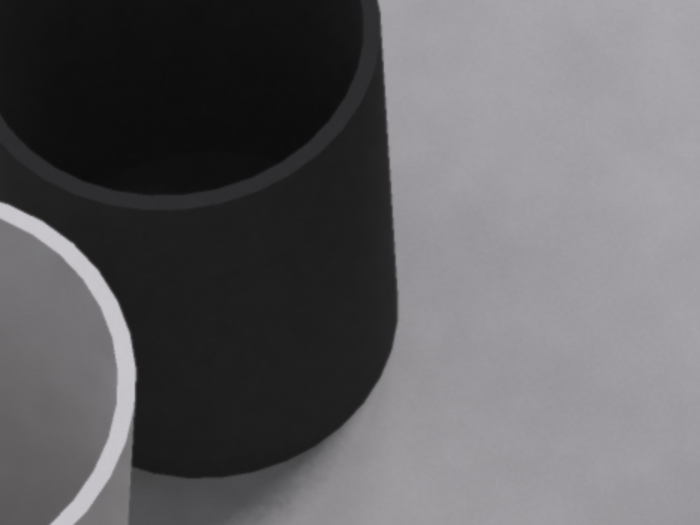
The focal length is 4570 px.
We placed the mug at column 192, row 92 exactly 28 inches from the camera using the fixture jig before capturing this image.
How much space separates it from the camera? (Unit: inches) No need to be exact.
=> The distance from the camera to the mug at column 192, row 92 is 28 inches.
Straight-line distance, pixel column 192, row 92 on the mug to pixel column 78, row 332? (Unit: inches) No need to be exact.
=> From pixel column 192, row 92 on the mug to pixel column 78, row 332 it is 4 inches.
